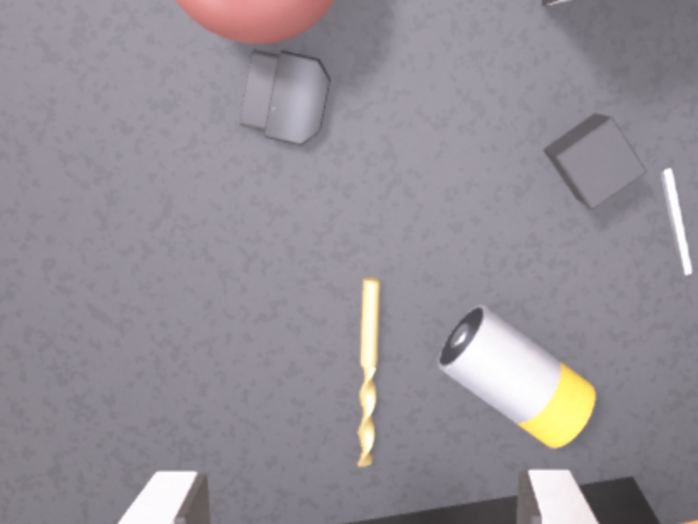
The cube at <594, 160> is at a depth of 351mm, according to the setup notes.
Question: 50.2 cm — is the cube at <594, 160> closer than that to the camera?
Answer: Yep

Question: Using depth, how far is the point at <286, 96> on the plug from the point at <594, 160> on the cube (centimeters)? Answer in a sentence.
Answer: It comes to 16.7 cm.

